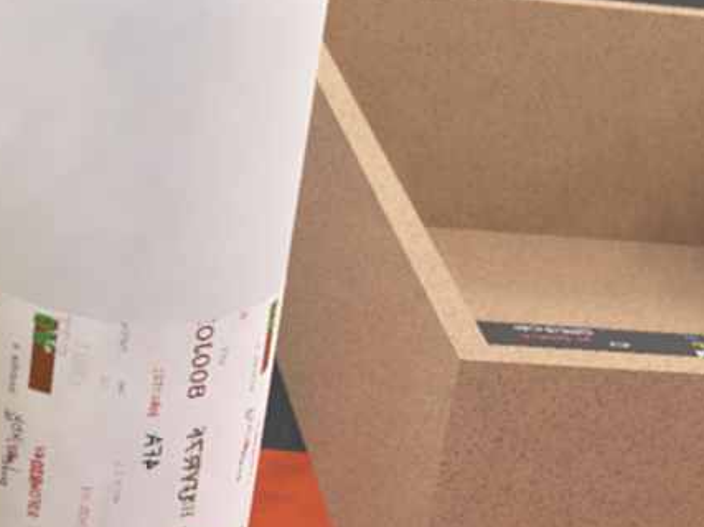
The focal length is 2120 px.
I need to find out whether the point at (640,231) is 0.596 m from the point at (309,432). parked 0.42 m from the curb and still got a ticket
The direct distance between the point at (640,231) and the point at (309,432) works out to 0.304 m.
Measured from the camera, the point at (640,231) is 1.044 m away.
